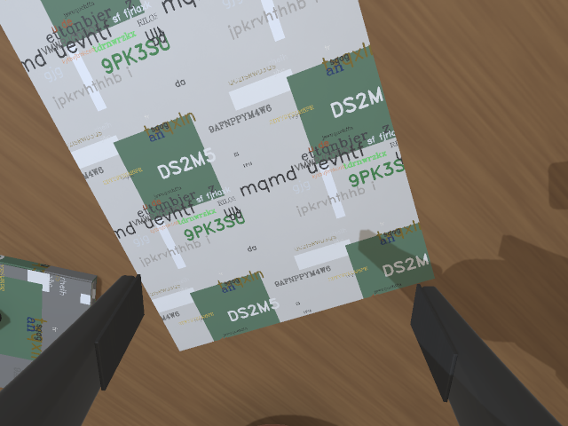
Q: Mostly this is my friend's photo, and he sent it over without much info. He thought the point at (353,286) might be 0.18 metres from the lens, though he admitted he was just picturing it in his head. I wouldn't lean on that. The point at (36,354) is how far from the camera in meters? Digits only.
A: 0.358
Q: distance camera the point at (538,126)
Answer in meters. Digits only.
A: 0.286
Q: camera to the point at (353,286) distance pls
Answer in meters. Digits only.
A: 0.334
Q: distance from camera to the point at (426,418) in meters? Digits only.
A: 0.38
